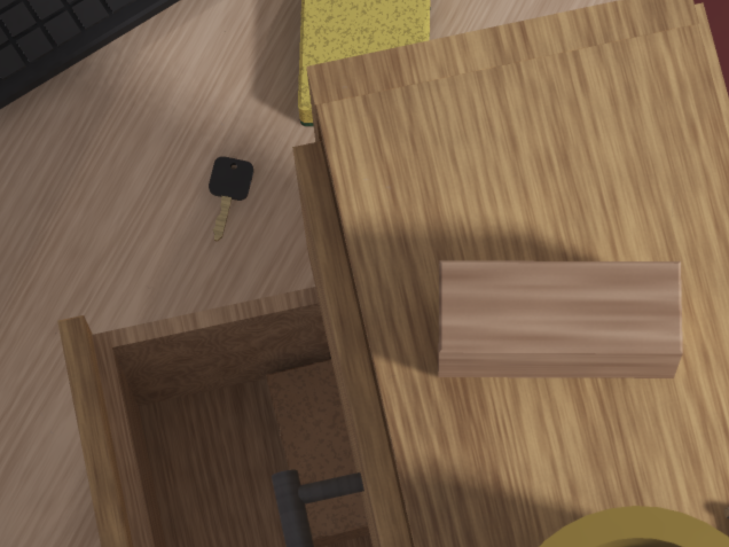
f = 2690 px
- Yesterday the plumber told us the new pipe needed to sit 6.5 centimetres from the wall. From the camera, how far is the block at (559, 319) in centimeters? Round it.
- 97 centimetres
